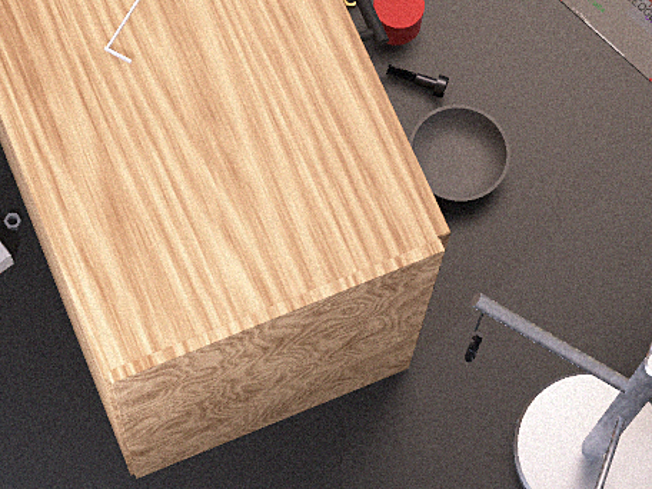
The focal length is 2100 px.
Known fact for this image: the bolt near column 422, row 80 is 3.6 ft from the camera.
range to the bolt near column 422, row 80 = 3.6 ft
